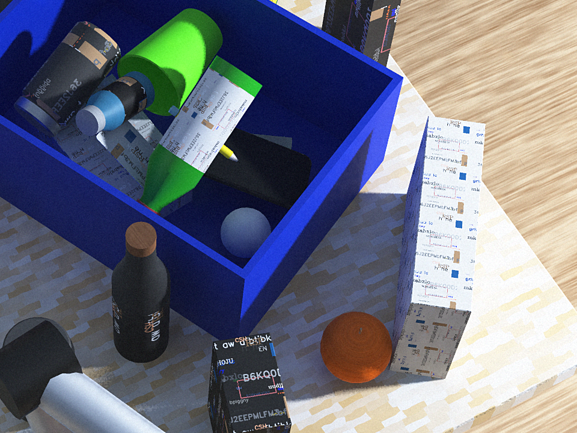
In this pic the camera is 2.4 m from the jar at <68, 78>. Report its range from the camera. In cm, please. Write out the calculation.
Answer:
Depth ~ 240.0 cm (your figure)
So the depth is 240.0 cm.
